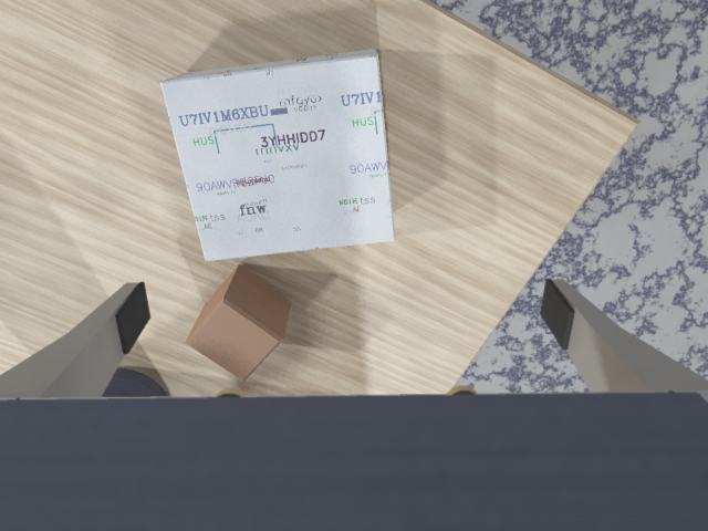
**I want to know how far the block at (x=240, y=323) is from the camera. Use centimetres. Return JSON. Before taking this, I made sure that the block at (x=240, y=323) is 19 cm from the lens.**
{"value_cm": 19}

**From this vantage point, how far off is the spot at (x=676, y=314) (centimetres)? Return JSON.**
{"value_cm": 81.8}

